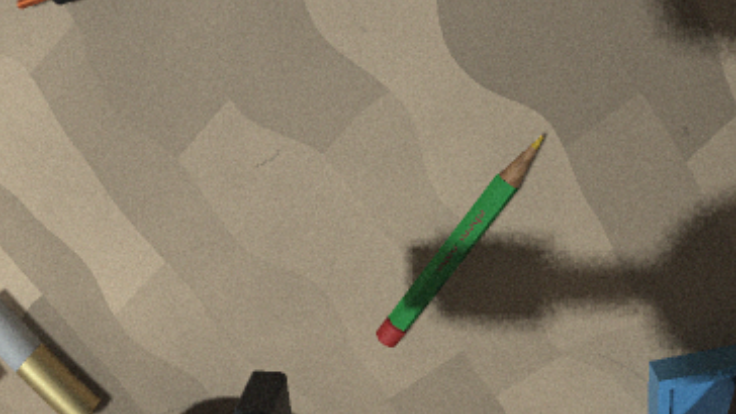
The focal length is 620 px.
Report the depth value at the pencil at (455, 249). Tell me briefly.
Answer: Estimated at 19.8 centimetres.
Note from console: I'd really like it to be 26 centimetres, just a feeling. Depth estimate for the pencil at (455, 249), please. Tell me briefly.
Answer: 19.8 centimetres or so.
